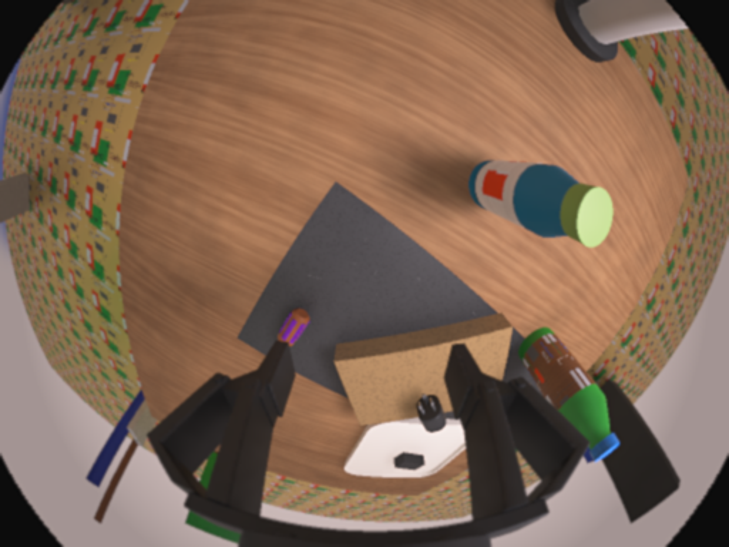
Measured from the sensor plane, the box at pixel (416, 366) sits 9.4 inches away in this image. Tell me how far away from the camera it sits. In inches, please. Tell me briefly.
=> 9.4 inches, as you mentioned.
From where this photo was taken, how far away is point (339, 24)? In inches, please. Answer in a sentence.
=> It's 5.3 inches away.
